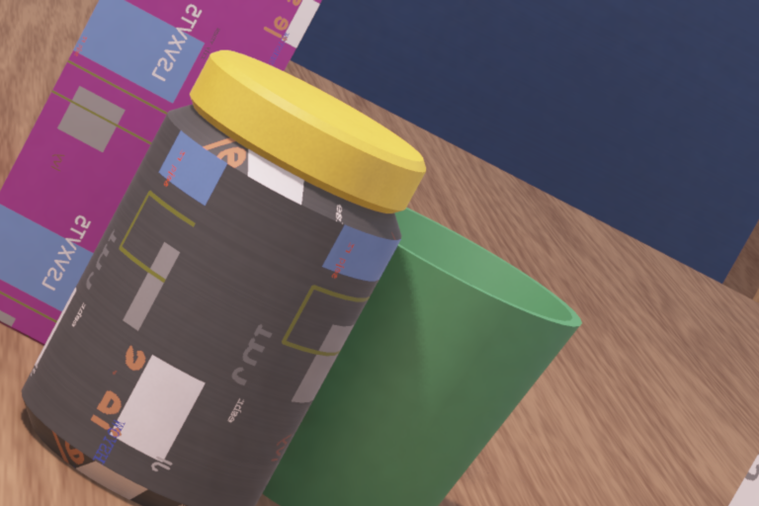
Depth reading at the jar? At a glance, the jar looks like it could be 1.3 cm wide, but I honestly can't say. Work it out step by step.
Physical span ~ 6.6 cm
Endpoints: (105, 231), (337, 355)
Apparent span = sqrt((337 - 105)**2 + (355 - 231)**2) = 263 px
Focal length ~ 3180 px
Distance = focal length * physical span / apparent span = 3180 * 6.6 / 263 = 79.8 cm
